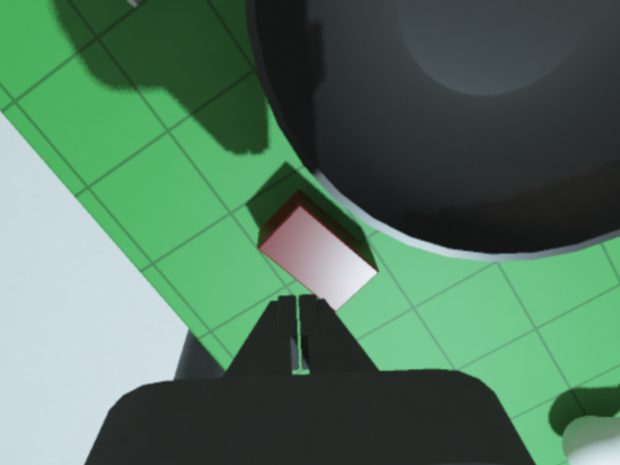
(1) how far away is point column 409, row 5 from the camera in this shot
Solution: 0.211 m
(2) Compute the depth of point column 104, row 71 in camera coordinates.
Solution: 0.218 m
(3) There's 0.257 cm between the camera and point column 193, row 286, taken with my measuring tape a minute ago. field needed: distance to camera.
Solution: I think there's been a mix-up: it looks like 0.257 m, not 0.257 cm.
